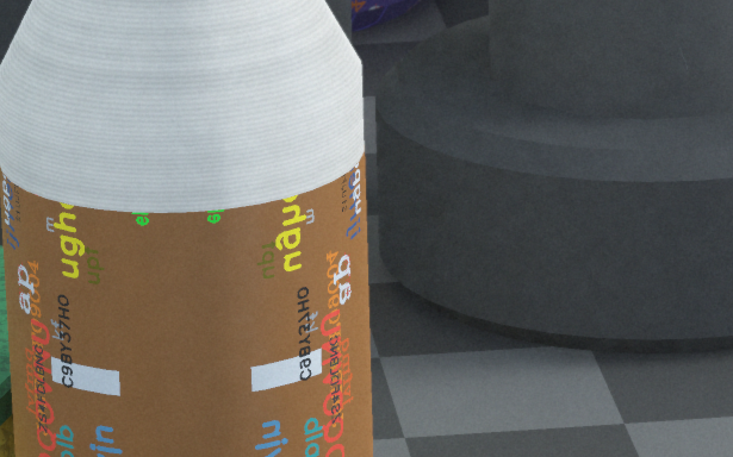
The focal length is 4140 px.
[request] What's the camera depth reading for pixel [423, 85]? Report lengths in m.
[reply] 0.7 metres.
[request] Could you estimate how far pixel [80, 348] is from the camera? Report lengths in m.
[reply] 0.55 metres.
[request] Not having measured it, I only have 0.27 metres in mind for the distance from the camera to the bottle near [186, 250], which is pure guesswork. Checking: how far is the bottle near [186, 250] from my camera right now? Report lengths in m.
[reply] 0.54 metres.
